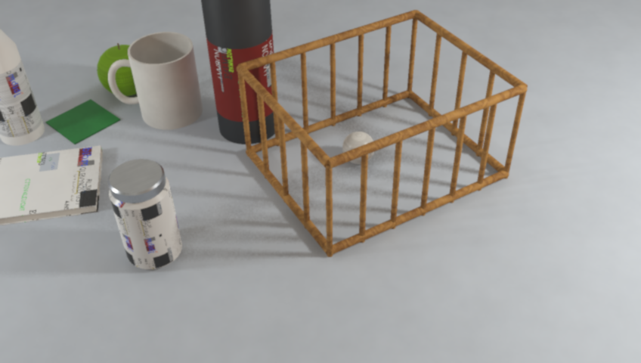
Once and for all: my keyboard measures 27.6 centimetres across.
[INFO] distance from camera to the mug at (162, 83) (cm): 96.7
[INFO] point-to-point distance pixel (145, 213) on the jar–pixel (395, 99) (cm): 45.6
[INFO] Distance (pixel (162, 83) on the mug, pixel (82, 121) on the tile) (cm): 15.8
